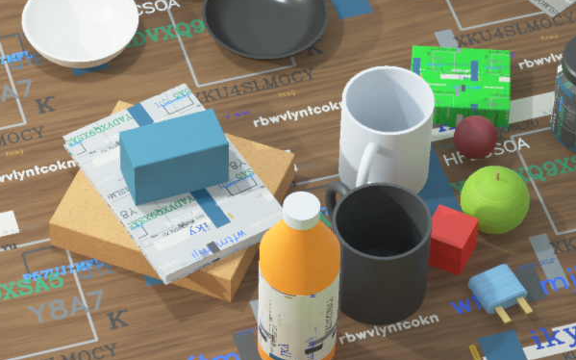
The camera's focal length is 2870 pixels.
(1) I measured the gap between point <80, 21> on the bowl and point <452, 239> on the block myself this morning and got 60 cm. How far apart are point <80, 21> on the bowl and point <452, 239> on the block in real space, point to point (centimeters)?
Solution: 60 cm
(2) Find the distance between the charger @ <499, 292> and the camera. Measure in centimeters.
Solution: 337 cm
